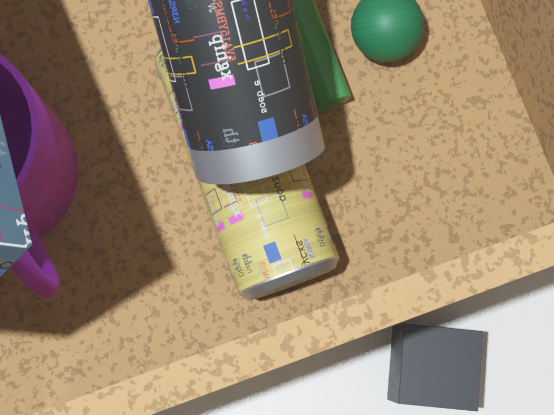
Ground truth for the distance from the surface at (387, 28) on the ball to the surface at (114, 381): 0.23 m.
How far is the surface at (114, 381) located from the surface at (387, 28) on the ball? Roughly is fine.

0.23 m

